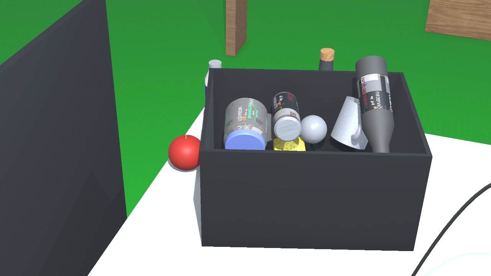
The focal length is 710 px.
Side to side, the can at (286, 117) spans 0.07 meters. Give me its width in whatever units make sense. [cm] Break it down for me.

Actual size ≈ 7.0 cm (from the question)
Answer: 7.0 cm
